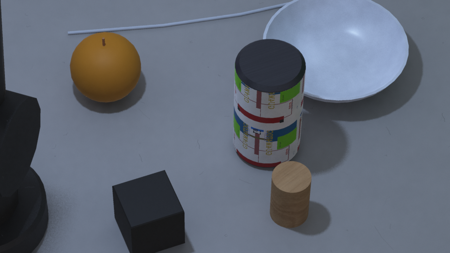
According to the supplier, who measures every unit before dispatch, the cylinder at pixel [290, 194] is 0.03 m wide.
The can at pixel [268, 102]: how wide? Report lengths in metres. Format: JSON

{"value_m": 0.05}

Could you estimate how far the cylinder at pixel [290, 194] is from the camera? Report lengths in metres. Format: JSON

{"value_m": 1.14}

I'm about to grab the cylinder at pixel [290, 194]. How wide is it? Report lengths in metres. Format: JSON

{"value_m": 0.03}

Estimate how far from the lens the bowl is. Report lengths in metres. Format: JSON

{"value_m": 1.29}

